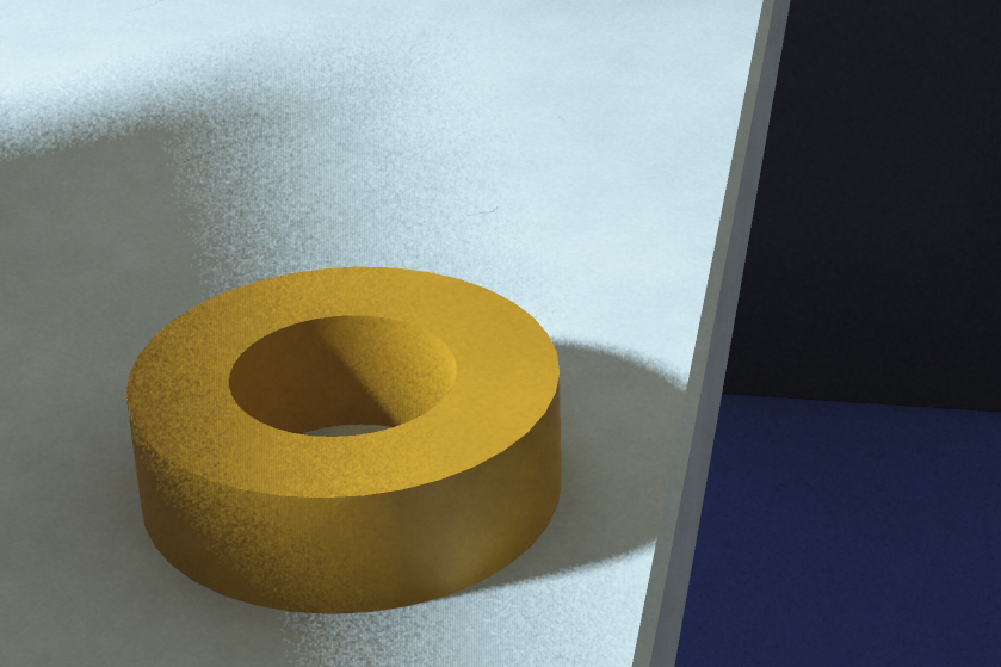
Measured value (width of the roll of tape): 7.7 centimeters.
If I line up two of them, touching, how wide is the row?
15.4 centimeters
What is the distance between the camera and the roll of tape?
41.2 centimeters
